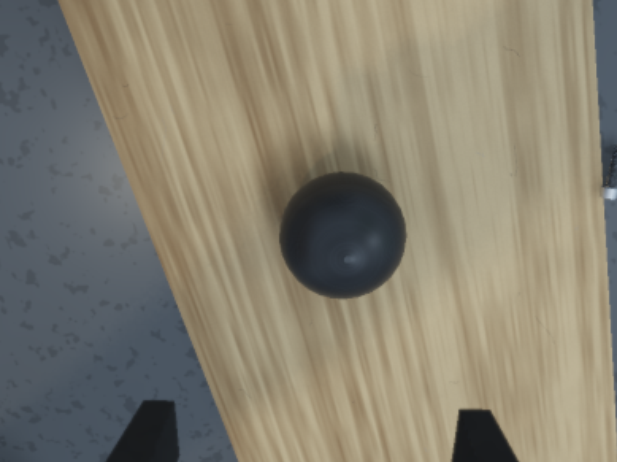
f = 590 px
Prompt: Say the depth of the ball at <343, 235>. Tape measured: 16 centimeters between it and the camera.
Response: 16 centimeters.

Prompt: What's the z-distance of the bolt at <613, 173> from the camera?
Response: It's 19 centimeters away.

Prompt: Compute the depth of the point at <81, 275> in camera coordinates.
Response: 20.4 centimeters.

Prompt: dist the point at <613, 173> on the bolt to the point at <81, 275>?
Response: It comes to 18 centimeters.

